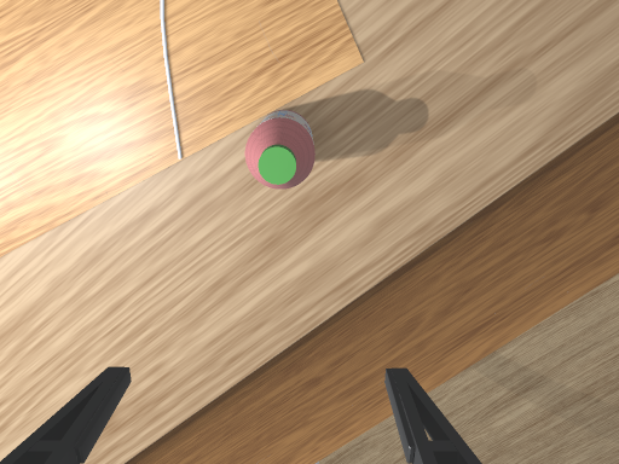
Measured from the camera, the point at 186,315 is 22.3 in away.
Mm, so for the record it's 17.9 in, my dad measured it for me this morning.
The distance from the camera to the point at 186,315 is 17.9 in.
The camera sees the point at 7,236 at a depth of 16.5 in.
